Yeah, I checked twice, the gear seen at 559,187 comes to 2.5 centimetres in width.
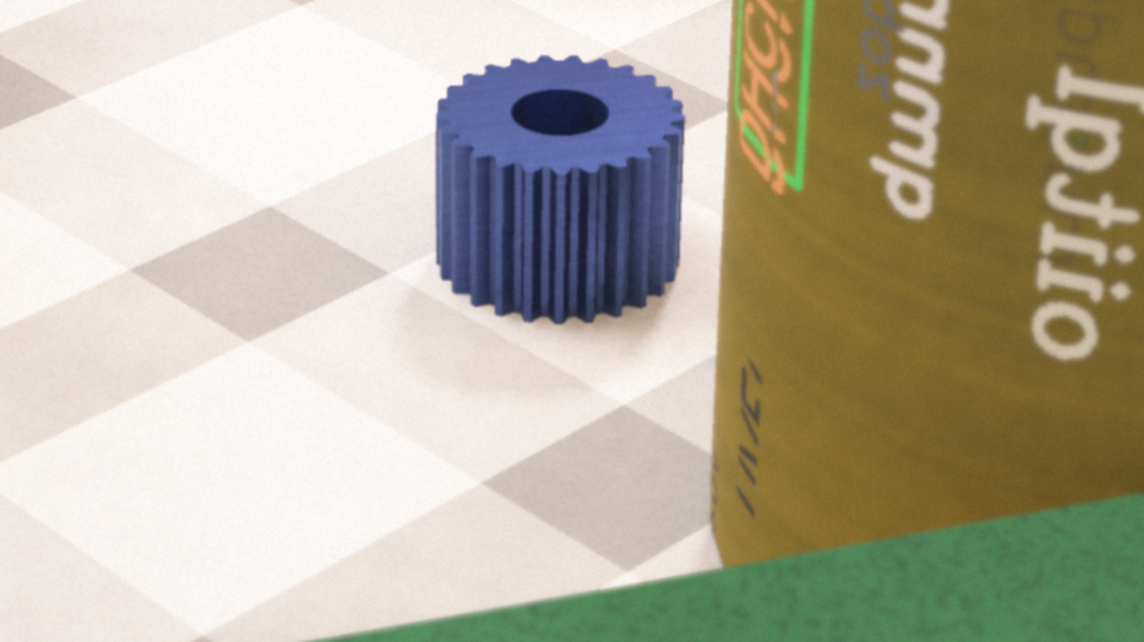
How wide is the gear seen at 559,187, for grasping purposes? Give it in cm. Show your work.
Physical span ≈ 2.5 cm, as given
There's nothing to calculate: the width is 2.5 cm.
